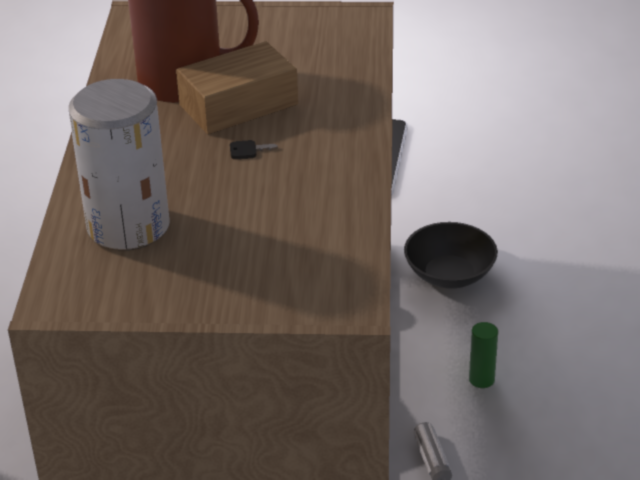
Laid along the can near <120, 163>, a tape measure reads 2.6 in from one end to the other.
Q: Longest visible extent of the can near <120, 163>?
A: 2.6 in
